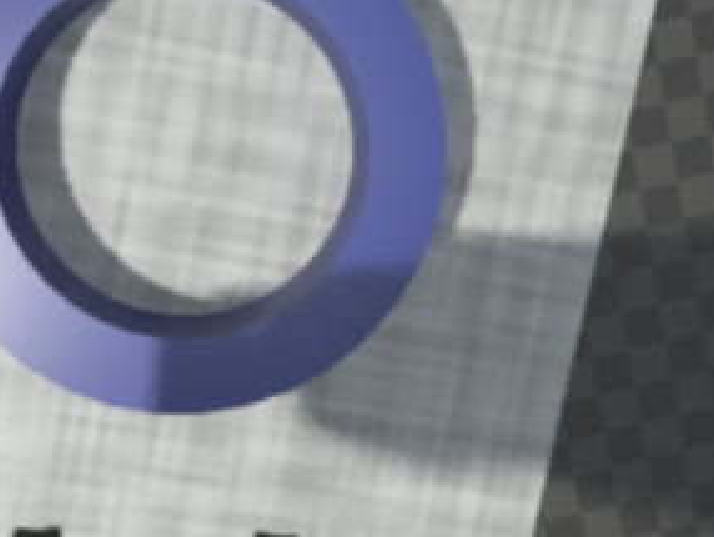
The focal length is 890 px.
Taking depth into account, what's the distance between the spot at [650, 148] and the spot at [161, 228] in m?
0.116m.

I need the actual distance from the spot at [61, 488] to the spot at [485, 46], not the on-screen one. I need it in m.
0.142m.

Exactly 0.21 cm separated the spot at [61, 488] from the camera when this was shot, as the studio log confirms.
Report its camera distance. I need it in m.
That 0.21 cm doesn't fit this picture. I'd estimate 0.206m.

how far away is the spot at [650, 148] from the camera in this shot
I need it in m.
0.215m.

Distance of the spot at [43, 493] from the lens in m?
0.205m.

